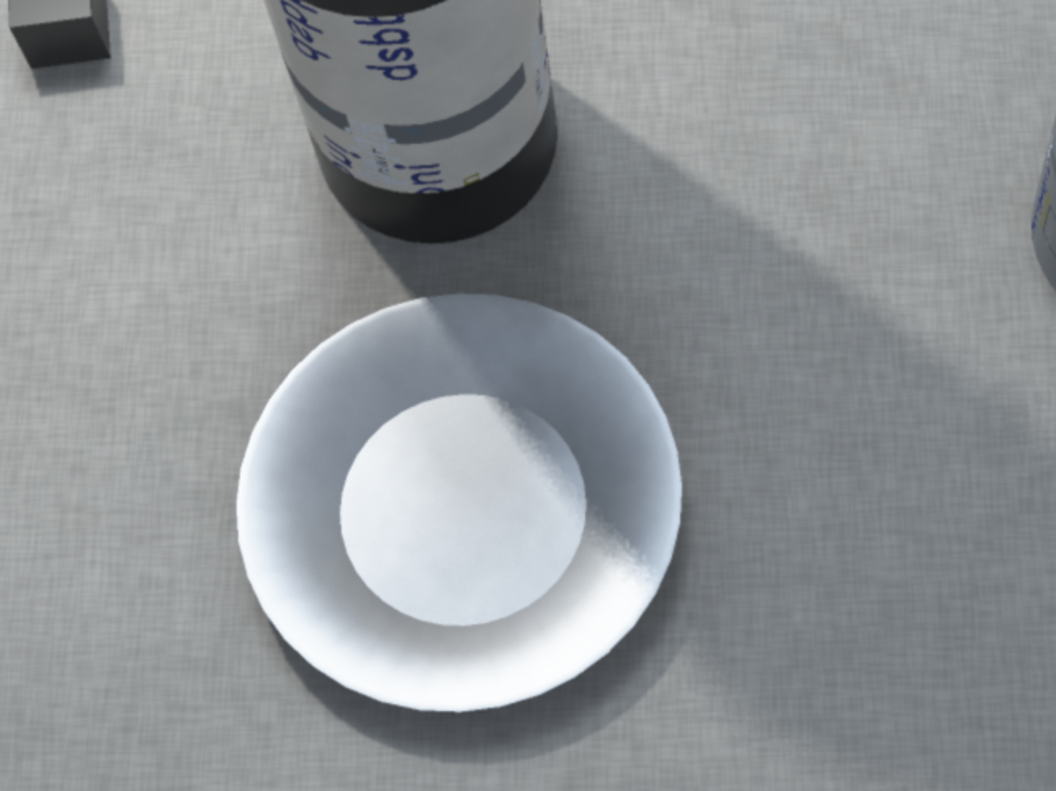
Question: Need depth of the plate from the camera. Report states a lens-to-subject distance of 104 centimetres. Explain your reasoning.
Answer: Depth ≈ 104.0 cm, as given
No estimate is needed, so the answer is 104.0 cm.
